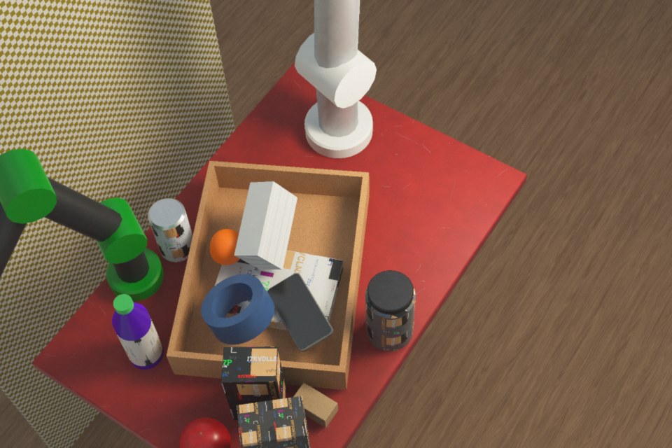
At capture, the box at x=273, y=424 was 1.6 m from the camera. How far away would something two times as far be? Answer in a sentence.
That comes to 3.2 m.

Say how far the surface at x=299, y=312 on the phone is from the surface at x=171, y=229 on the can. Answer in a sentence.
The straight-line distance between the surface at x=299, y=312 on the phone and the surface at x=171, y=229 on the can is 0.28 m.

